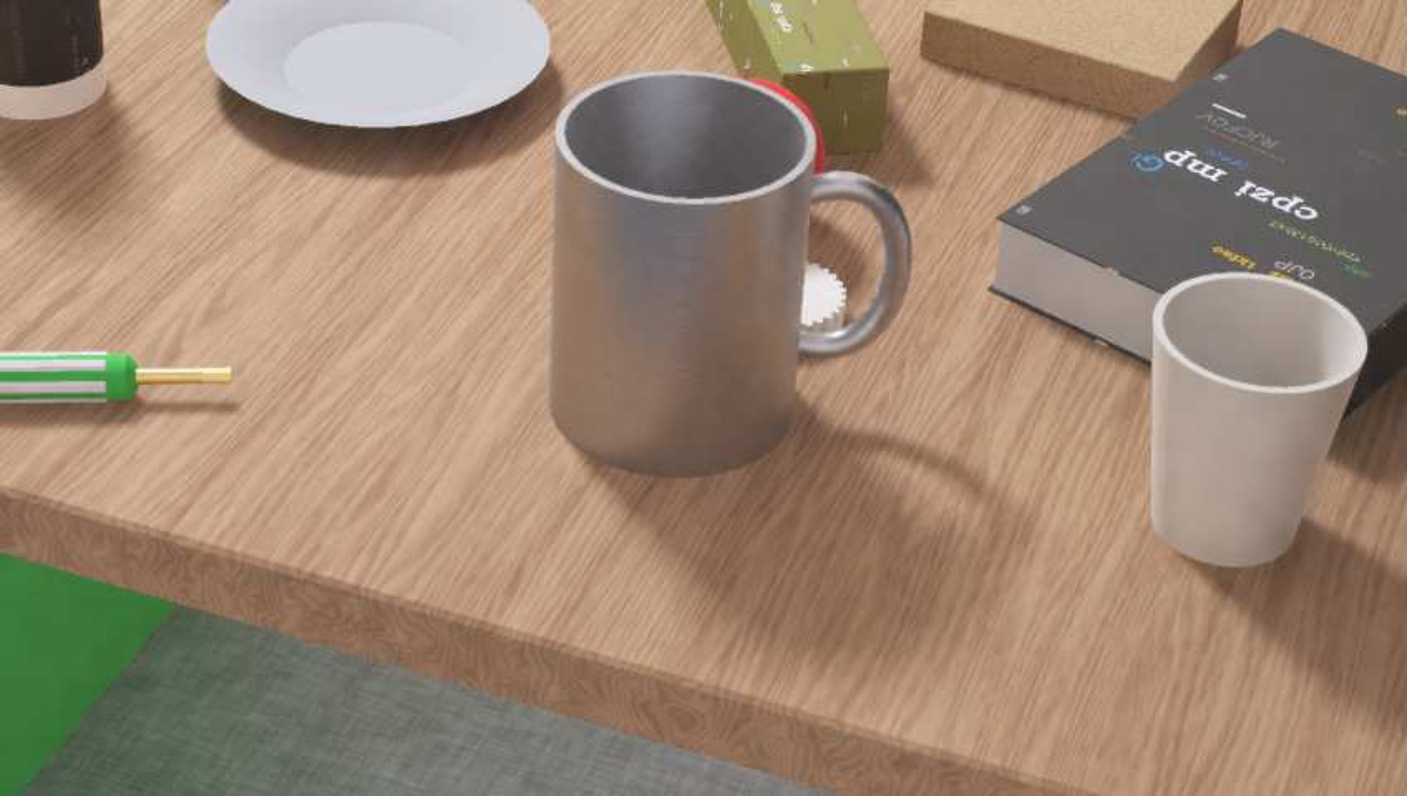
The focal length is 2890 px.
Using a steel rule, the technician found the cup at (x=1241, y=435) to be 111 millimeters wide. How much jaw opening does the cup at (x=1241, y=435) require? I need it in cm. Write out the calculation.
Real size = 11.1 cm (given)
So the width is 11.1 cm.
